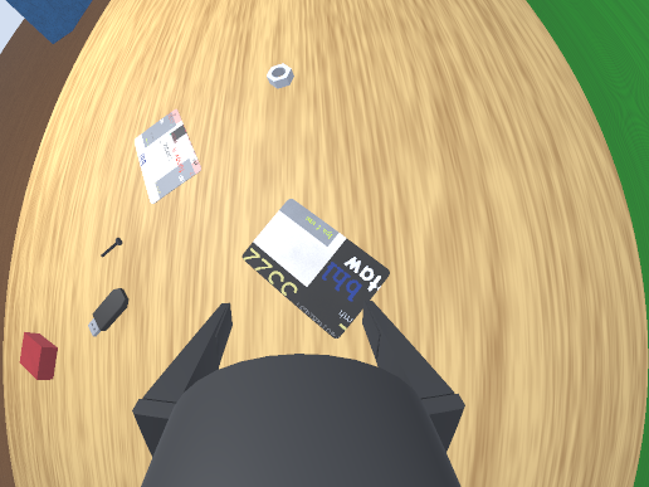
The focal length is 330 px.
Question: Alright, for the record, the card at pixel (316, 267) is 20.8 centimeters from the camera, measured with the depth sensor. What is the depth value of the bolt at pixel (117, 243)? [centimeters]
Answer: 23.5

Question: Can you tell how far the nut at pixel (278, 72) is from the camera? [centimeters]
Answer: 25.4

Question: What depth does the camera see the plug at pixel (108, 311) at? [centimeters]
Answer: 21.8

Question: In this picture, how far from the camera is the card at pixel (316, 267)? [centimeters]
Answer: 20.8

